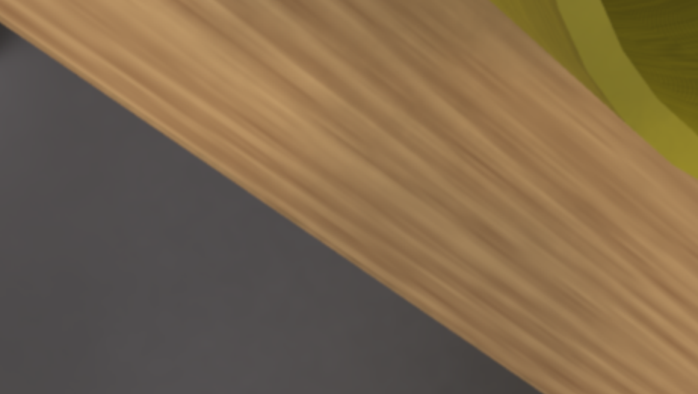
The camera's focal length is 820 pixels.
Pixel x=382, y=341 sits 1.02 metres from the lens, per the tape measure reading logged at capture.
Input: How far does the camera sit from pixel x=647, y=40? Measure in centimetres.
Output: approximately 10 cm
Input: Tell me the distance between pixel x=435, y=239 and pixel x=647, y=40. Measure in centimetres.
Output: approximately 6.8 cm
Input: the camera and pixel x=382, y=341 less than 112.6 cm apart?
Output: yes
